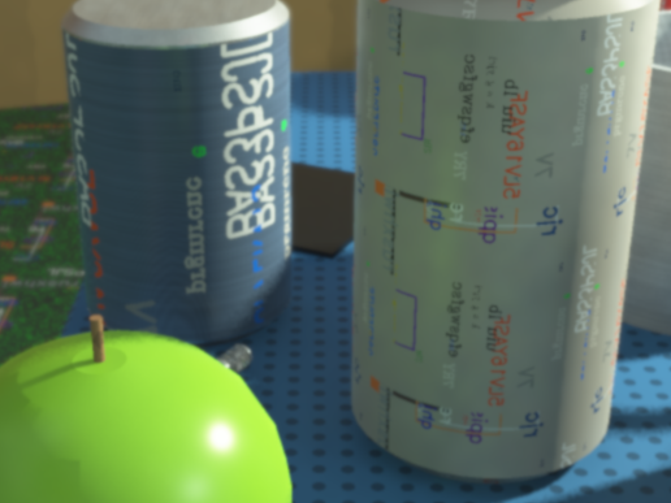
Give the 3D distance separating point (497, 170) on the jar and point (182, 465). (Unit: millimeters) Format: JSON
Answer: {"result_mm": 110}
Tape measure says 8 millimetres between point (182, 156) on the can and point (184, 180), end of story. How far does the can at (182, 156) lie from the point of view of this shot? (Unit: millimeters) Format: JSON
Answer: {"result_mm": 386}
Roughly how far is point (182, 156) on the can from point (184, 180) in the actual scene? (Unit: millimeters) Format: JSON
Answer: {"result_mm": 8}
